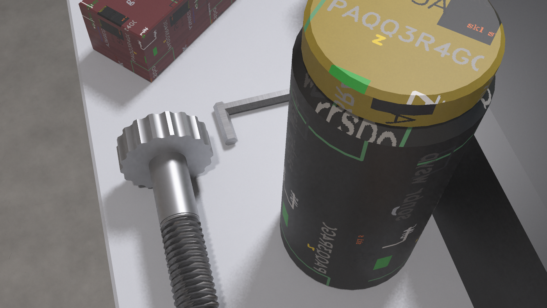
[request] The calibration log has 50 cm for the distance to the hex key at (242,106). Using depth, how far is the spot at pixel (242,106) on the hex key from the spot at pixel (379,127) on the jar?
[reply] about 24.5 cm
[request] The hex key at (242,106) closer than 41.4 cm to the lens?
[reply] no
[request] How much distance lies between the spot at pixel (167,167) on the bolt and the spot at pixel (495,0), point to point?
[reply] about 36.3 cm
